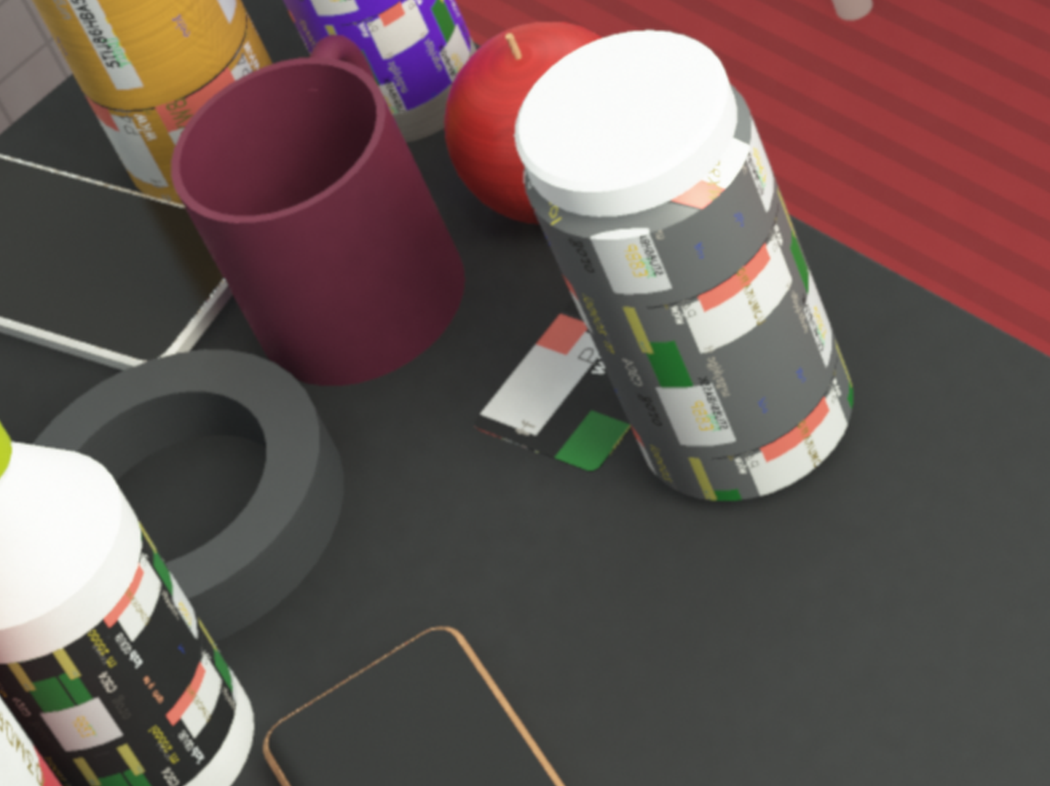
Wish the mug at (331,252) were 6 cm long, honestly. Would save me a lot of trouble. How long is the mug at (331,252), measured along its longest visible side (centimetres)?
11

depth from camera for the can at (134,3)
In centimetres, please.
127

